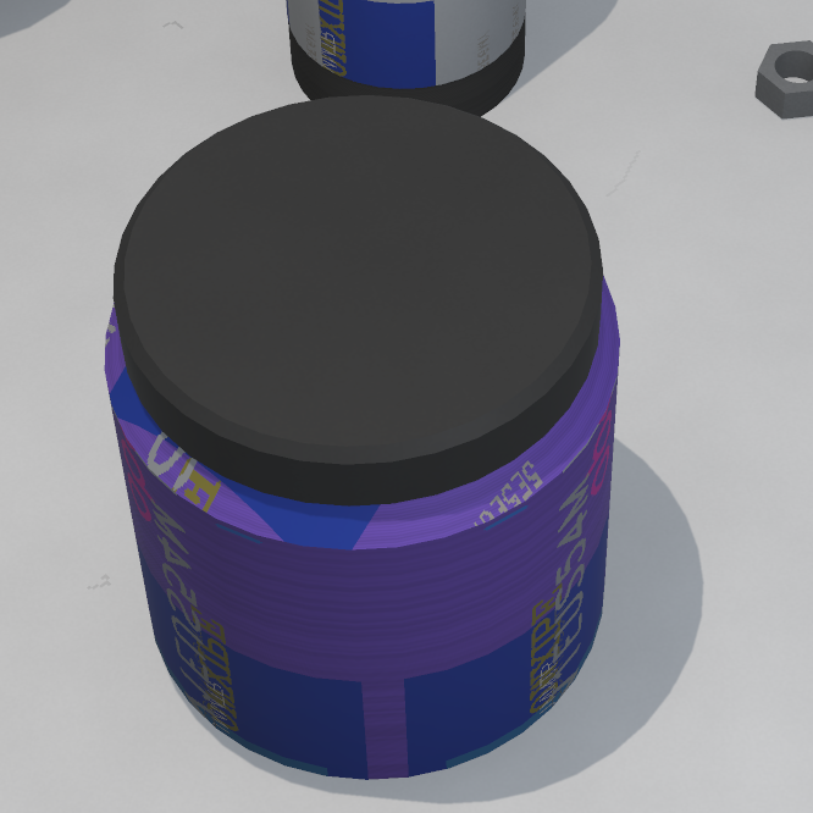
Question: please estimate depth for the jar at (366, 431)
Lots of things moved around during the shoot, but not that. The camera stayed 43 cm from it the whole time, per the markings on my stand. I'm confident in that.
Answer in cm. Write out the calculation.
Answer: Distance = 43.0 cm, as given
So the depth is 43.0 cm.
